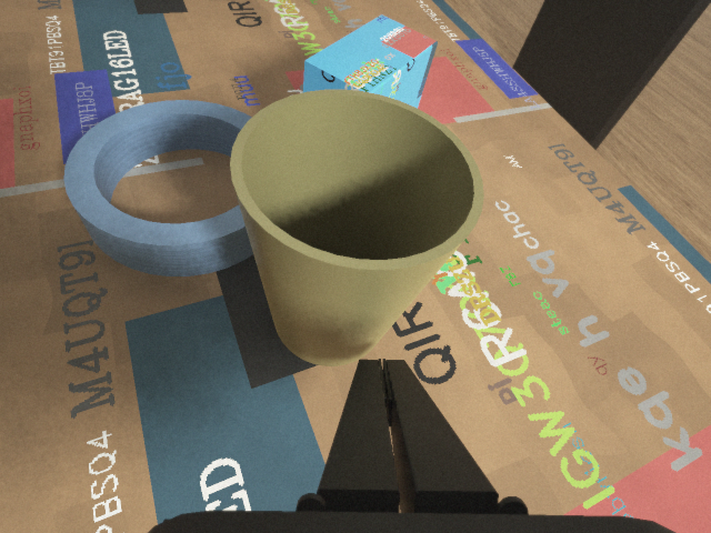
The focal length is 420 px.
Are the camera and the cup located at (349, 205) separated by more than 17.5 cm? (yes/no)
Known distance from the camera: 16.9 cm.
no

